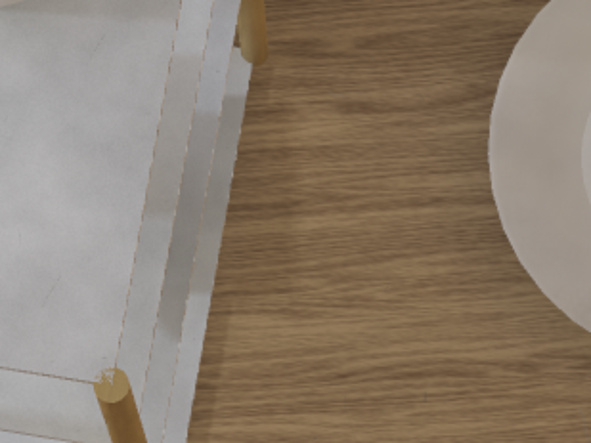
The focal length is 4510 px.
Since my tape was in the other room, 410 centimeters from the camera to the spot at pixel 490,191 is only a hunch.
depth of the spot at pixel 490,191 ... 241 centimeters
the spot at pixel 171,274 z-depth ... 222 centimeters
